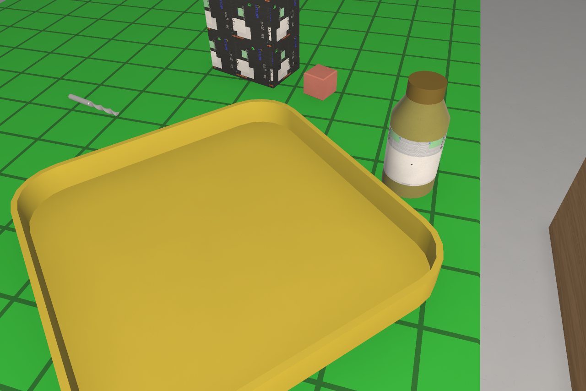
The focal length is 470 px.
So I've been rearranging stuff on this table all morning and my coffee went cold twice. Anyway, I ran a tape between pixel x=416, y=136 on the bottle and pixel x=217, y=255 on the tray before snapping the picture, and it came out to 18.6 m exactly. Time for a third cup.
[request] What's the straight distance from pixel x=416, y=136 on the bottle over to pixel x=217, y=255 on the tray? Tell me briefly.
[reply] I think there's been a mix-up: it looks like 18.6 centimeters, not 18.6 m.
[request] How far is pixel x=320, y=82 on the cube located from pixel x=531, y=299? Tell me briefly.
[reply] 84.2 centimeters or so.
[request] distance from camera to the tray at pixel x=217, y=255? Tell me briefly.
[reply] 37.2 centimeters or so.
